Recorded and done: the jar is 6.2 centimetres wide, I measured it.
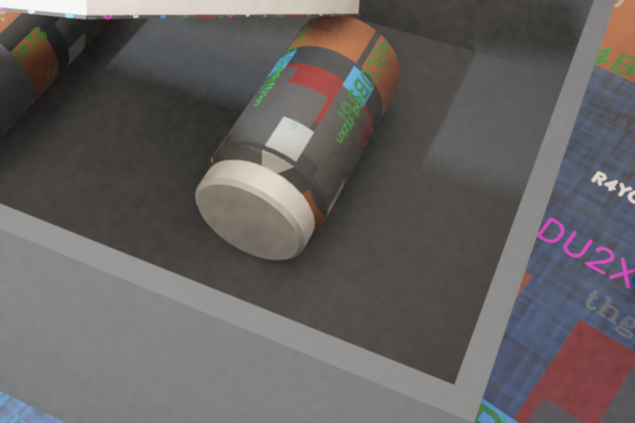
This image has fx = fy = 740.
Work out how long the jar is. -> 13.7 centimetres
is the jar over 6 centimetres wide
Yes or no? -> yes
